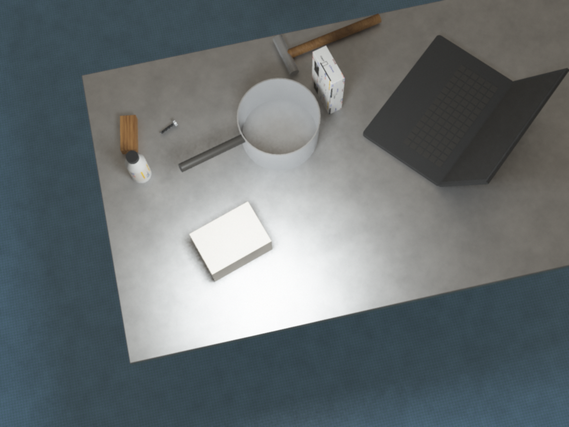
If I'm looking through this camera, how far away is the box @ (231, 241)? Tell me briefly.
1.98 metres or so.
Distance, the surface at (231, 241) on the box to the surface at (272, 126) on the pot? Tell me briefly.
Straight line: 0.34 metres.
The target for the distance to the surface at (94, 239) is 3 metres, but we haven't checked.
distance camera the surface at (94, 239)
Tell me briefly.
2.91 metres.
